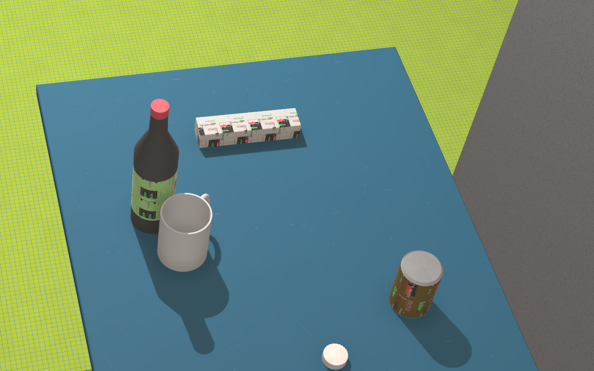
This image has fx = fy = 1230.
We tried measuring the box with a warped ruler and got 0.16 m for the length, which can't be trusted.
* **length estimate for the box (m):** 0.2
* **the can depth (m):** 2.08
